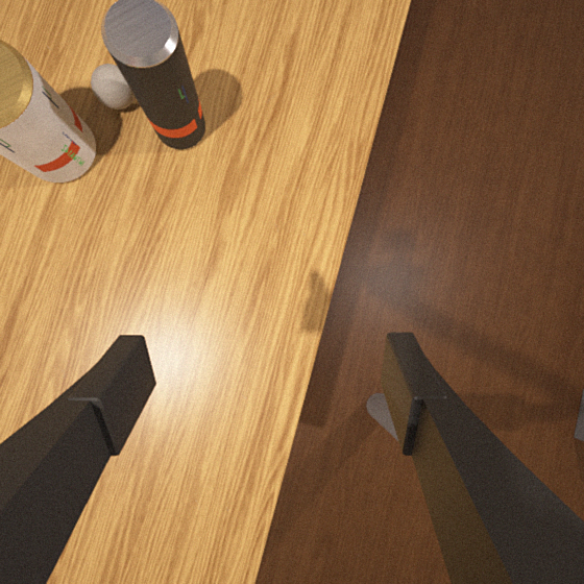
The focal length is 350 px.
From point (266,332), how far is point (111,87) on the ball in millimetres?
Approx. 285 millimetres
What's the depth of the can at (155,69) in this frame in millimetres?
Approx. 250 millimetres
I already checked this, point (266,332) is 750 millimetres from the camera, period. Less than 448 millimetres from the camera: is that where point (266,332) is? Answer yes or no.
No
